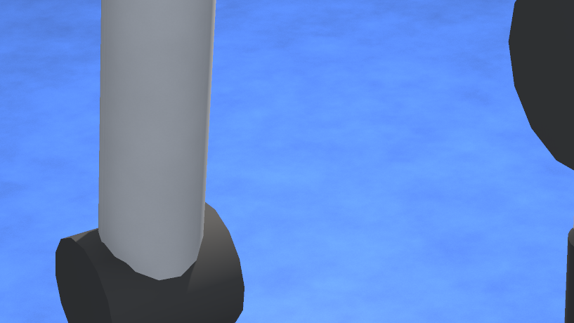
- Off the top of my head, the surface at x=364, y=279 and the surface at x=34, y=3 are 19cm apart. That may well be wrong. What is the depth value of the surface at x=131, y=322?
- 107.9cm.
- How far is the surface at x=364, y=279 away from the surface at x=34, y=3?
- 67.4cm.
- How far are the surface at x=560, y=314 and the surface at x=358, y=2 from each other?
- 64cm.
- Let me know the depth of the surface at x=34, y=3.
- 202.7cm.
